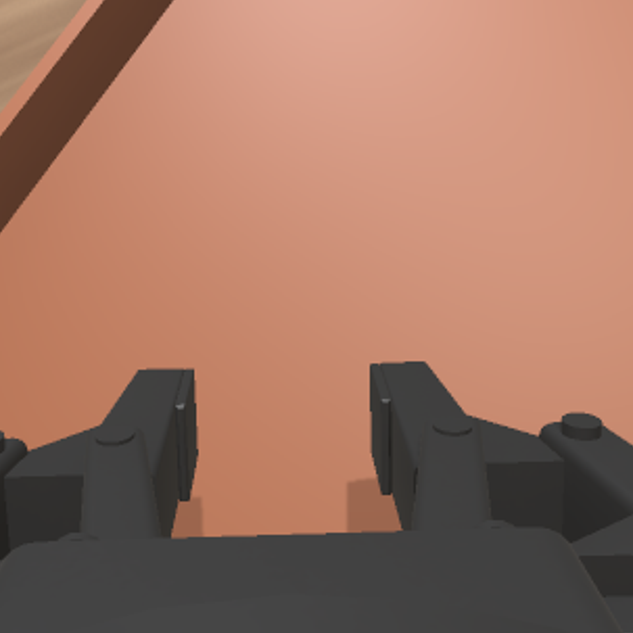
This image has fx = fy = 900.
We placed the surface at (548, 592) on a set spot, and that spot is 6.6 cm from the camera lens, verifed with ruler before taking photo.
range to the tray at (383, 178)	19.8 cm
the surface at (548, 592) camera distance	6.6 cm
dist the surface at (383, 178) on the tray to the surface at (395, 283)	2.4 cm
